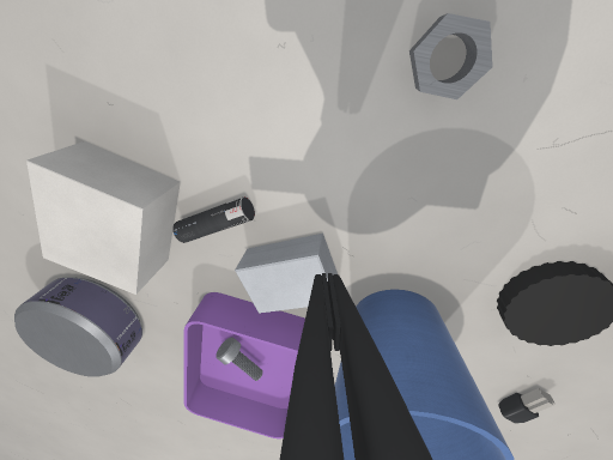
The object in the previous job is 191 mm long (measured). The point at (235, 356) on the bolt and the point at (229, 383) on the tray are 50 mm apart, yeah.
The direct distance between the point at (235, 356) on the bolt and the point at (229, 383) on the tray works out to 50 mm.
